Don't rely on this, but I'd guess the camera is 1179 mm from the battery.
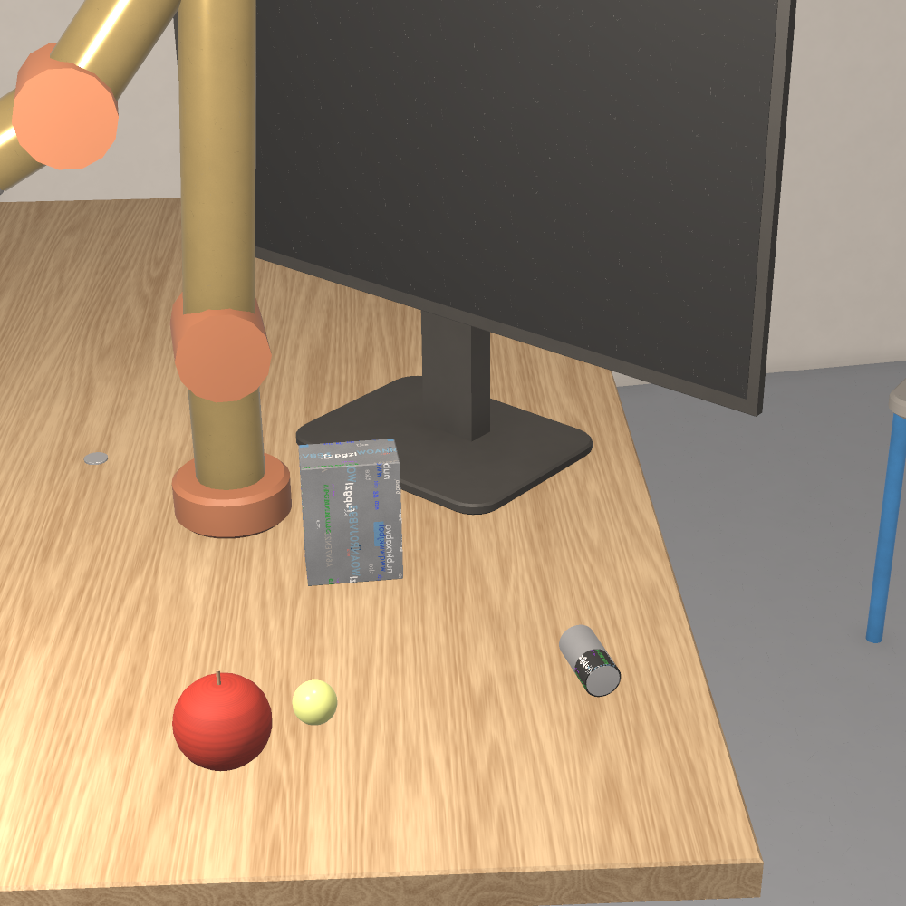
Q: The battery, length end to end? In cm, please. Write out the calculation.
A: Distance ≈ 110.7 cm
Edge pixels: (568, 628), (611, 693)
Apparent span = √((611 − 568)² + (693 − 628)²) = 78 px
Focal length ≈ 1650 px
Real span = distance × apparent span ÷ focal length = 110.7 × 78 ÷ 1650 = 5.2 cm
